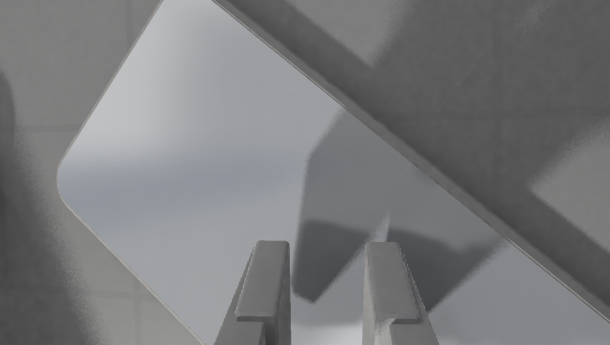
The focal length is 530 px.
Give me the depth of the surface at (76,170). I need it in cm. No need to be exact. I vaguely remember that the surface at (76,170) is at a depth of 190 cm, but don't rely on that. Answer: The range from the camera to the surface at (76,170) is 14 cm.
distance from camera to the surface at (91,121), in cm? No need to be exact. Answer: Relative to the camera, the surface at (91,121) sits at a depth of 14 cm.
